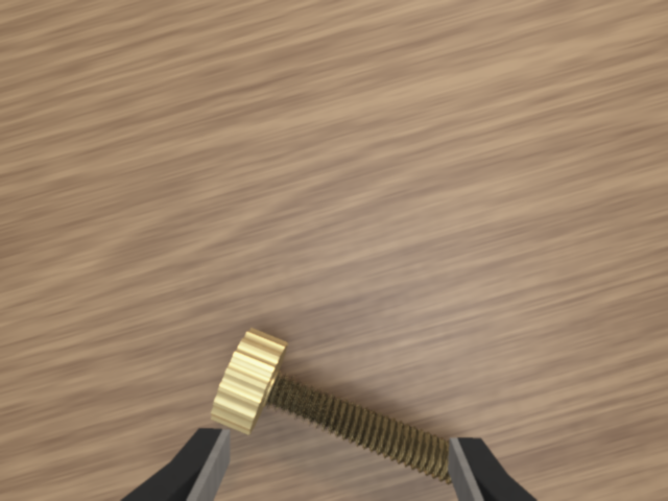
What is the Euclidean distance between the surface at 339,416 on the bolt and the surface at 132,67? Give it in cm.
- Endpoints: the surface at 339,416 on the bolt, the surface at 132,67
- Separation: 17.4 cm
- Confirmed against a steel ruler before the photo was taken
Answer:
17.4 cm
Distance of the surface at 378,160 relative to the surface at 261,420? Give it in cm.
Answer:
12.1 cm
